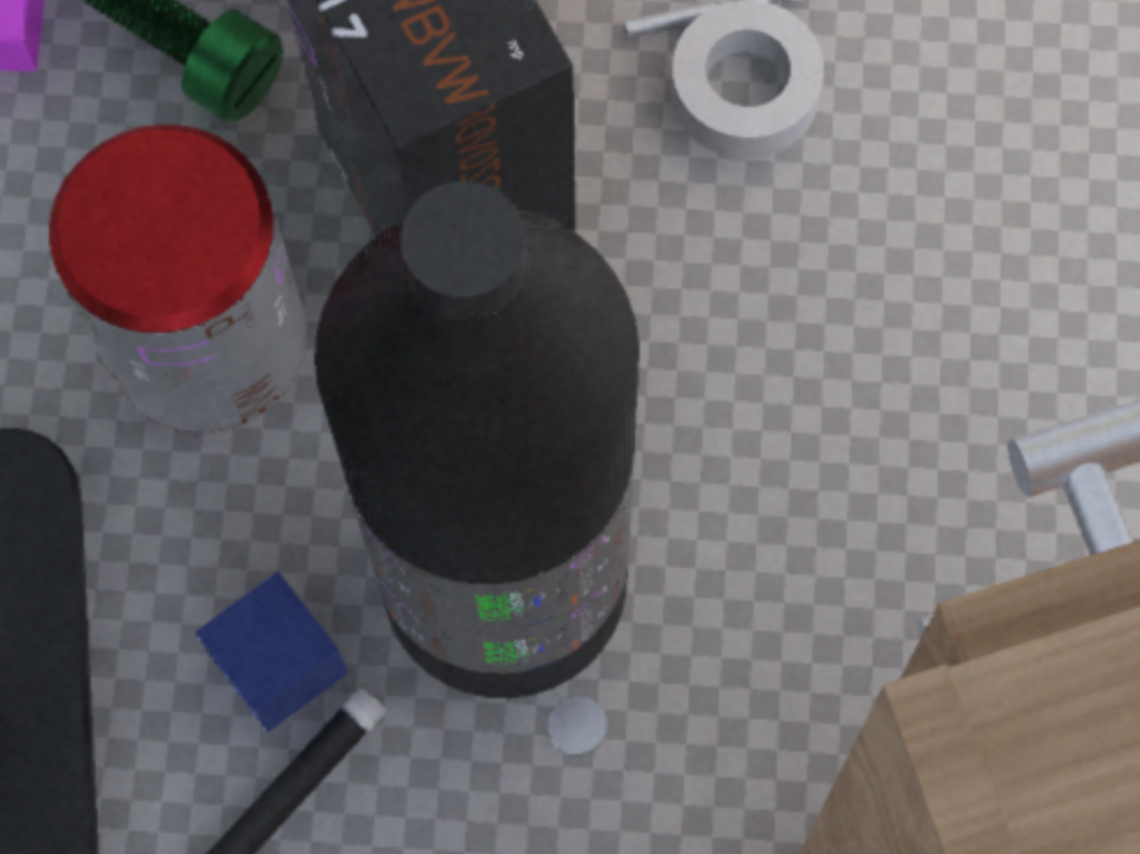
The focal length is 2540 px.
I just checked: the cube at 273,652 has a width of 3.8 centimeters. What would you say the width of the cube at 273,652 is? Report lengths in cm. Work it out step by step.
Real size = 3.8 cm (given)
No estimate is needed, so the answer is 3.8 cm.
